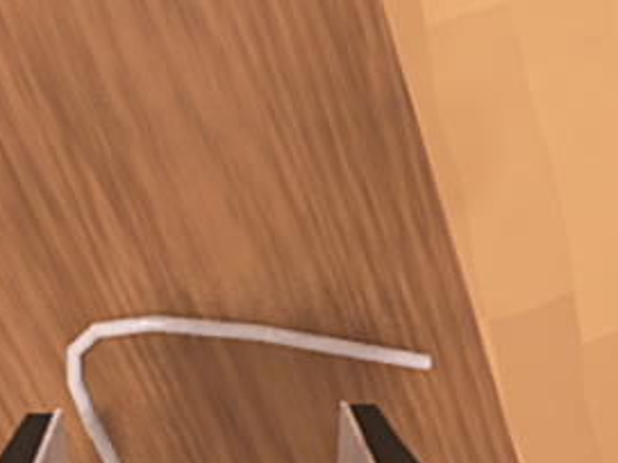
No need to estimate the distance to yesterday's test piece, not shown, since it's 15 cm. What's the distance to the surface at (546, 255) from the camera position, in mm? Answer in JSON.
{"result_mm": 179}
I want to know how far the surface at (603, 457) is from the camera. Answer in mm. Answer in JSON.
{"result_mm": 199}
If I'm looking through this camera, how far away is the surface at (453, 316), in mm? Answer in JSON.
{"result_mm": 177}
